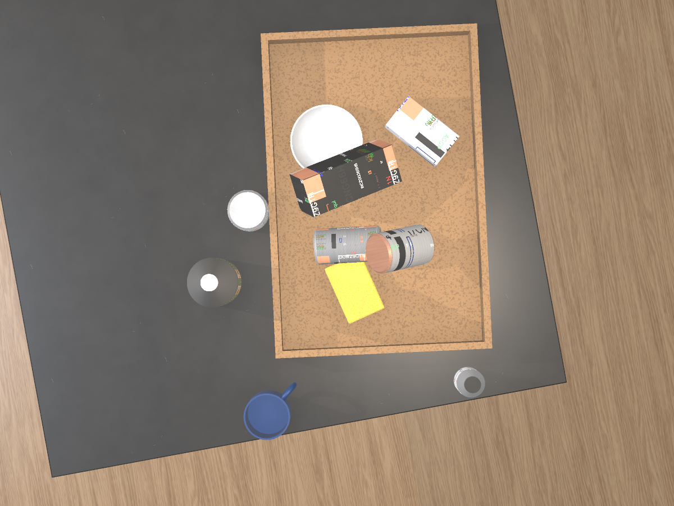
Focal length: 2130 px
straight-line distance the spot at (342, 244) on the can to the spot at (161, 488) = 1.2m
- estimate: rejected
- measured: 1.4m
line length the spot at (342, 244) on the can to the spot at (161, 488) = 1.4m
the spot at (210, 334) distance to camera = 4.9m
